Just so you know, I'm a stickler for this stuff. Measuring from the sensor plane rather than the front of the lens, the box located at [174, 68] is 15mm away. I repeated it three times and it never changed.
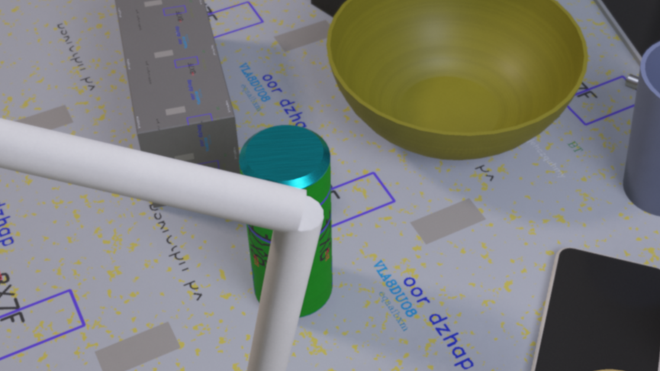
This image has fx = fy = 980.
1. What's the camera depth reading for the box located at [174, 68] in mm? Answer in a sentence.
I think there's been a mix-up: it looks like 699mm, not 15mm.
